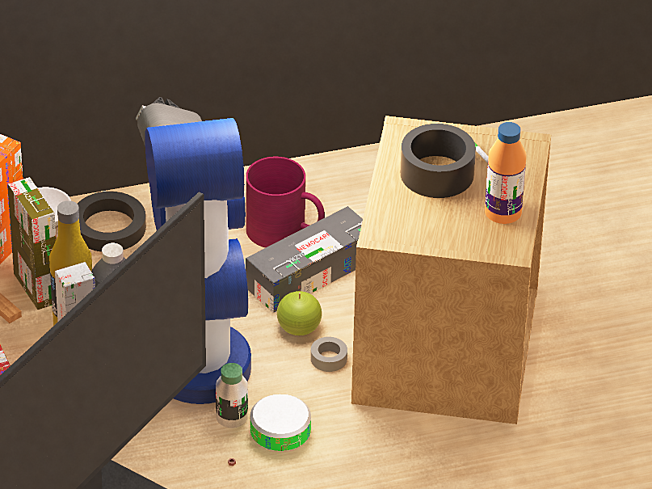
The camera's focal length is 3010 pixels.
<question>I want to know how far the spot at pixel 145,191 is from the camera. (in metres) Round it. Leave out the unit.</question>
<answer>4.6</answer>
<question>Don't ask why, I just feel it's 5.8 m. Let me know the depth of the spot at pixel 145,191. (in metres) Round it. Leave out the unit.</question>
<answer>4.6</answer>
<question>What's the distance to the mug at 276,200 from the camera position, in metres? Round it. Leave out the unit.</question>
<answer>4.4</answer>
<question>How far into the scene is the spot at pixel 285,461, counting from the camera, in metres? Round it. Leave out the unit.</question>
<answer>4.2</answer>
